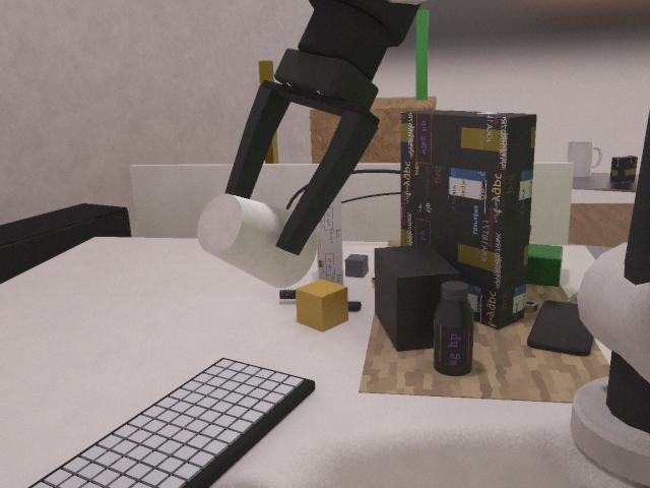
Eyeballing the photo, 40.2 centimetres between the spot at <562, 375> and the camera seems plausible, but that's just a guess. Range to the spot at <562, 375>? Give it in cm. 68.2 cm
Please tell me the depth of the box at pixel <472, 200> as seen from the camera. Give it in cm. 79.2 cm
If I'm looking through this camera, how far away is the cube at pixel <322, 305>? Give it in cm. 80.8 cm
